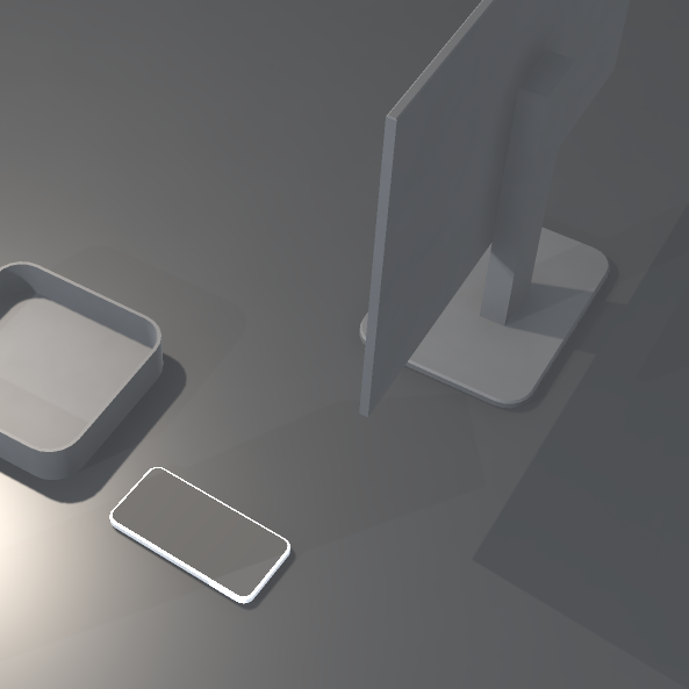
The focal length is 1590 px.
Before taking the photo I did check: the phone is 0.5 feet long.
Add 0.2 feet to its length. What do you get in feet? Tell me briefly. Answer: Going by the figure you gave, it's 0.7 feet.
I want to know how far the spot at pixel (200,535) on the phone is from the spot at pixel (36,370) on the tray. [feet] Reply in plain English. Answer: Straight-line distance, the spot at pixel (200,535) on the phone to the spot at pixel (36,370) on the tray: 0.8 feet.
